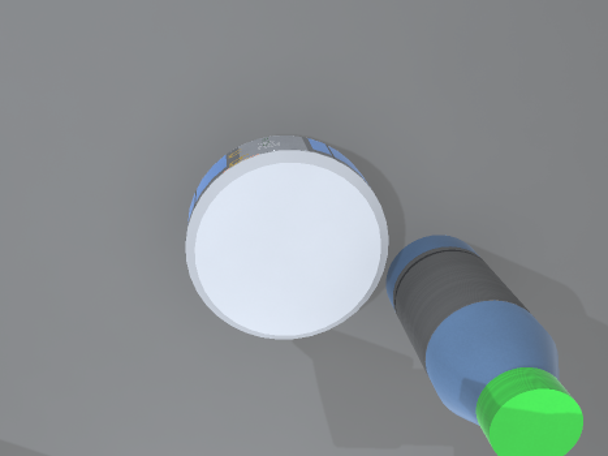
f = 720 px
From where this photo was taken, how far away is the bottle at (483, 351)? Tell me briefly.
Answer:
25.6 cm or so.
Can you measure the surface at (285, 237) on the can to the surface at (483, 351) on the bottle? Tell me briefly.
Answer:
Just about 8.9 cm.
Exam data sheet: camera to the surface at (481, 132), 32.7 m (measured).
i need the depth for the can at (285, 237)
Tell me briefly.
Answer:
It's about 29.6 cm away.
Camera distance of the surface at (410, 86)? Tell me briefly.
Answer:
31.6 cm from the camera.
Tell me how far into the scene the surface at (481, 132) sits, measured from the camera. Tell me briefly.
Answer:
About 32.7 cm, going by the photo. Is 32.7 m a typo?
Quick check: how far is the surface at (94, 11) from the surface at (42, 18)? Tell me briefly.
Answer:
~2.2 cm
